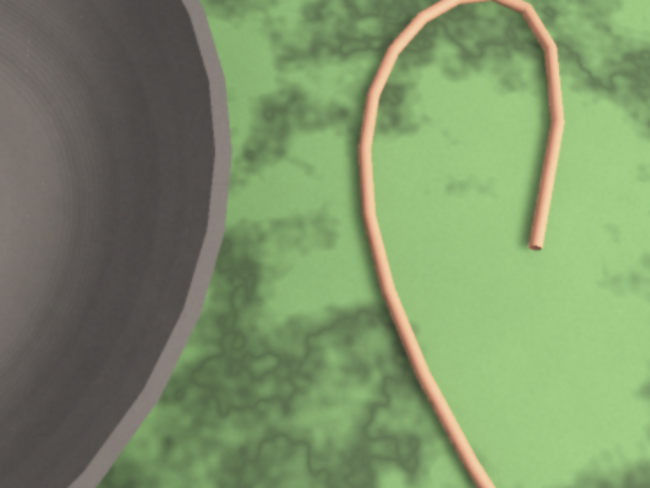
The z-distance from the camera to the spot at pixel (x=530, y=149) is 17.3 cm.
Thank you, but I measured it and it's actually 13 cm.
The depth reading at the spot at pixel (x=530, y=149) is 13 cm.
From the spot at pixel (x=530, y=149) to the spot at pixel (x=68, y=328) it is 8.7 cm.
